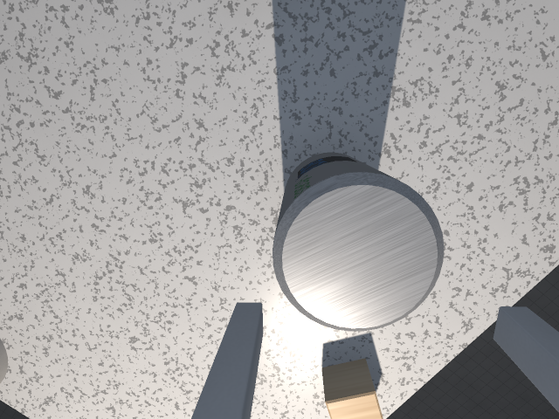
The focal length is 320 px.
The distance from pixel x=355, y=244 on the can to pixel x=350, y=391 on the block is 17.4 centimetres.
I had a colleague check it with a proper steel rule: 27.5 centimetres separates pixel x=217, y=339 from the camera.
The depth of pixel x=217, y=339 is 27.5 centimetres.
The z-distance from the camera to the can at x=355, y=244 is 12.1 centimetres.
